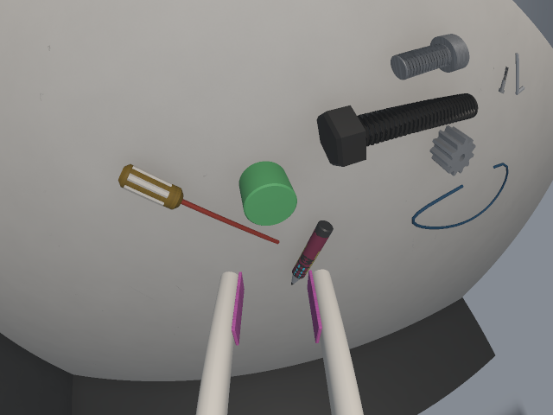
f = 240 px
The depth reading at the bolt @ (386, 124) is 12.4 cm.
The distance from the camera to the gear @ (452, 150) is 15.3 cm.
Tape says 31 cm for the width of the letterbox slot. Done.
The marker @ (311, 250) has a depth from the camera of 20.2 cm.
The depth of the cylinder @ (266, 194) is 13.3 cm.
